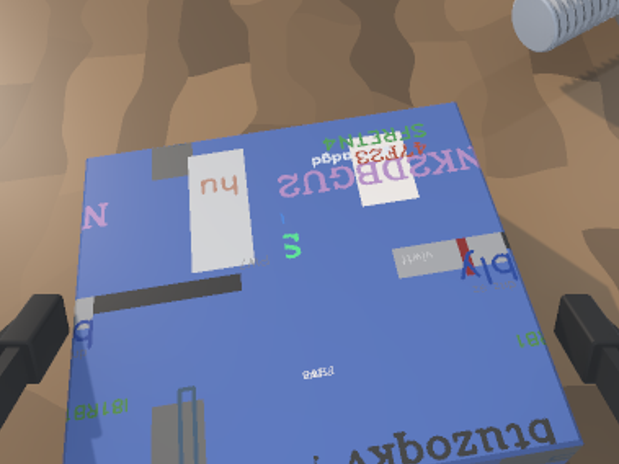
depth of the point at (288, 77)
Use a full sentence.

Relative to the camera, the point at (288, 77) sits at a depth of 22 centimeters.

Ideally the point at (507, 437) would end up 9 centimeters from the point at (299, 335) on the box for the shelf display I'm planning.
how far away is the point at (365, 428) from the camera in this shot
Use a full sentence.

Measured from the camera, the point at (365, 428) is 12 centimeters away.

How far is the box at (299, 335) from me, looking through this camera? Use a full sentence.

The z-distance from the camera to the box at (299, 335) is 13 centimeters.

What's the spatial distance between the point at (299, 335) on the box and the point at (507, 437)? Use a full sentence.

From the point at (299, 335) on the box to the point at (507, 437) it is 4 centimeters.

